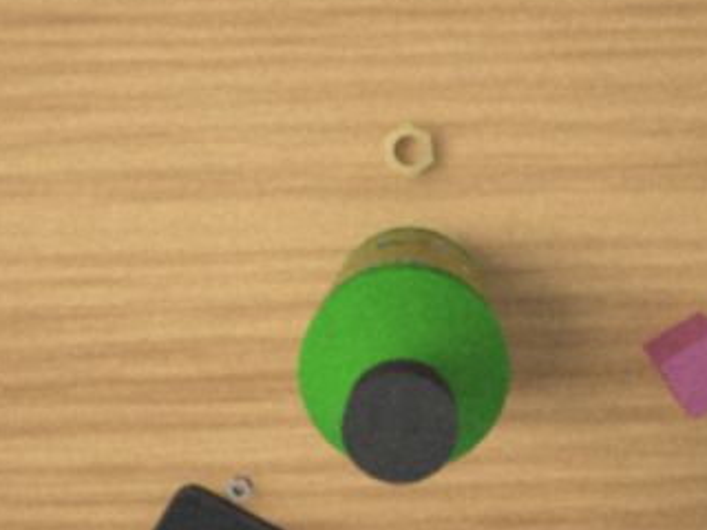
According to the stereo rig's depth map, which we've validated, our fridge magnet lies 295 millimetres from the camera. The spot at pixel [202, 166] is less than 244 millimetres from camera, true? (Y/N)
N
